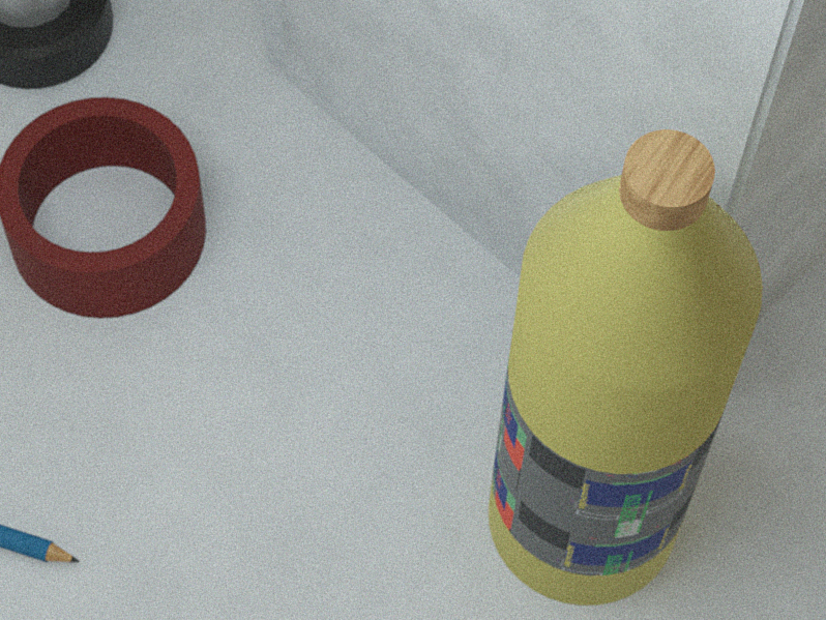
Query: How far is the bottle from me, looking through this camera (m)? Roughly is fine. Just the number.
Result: 0.71
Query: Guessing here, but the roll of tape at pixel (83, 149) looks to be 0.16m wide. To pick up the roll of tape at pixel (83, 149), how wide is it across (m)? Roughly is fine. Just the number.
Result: 0.1
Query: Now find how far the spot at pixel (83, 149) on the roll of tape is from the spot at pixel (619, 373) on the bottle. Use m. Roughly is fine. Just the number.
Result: 0.39
